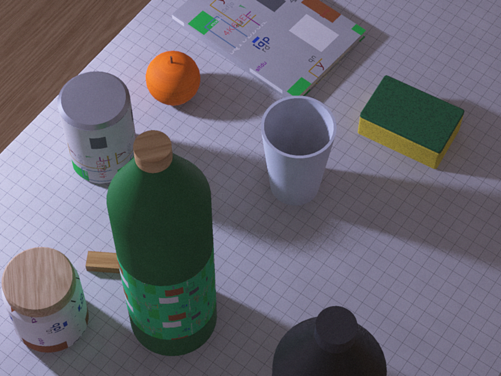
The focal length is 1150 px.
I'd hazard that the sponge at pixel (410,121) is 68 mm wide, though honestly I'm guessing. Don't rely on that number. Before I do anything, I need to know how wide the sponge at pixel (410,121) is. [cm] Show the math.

Depth ≈ 125.9 cm
Edges: (395, 151), (423, 92)
Size in the image = √((423 - 395)² + (151 - 92)²) = 65 px
True size = depth · size in the image / focal length = 125.9 · 65 / 1150 = 7.1 cm
